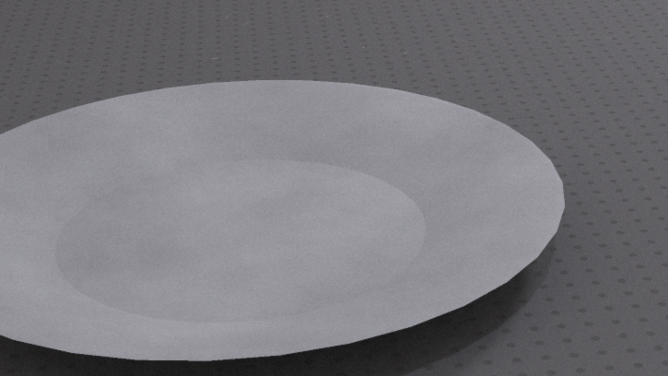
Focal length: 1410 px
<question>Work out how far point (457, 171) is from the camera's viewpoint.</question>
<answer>19.6 inches</answer>
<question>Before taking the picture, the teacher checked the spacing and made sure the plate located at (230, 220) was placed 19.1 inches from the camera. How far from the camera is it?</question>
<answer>19.1 inches</answer>
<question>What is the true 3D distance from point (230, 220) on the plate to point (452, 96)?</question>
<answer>5.9 inches</answer>
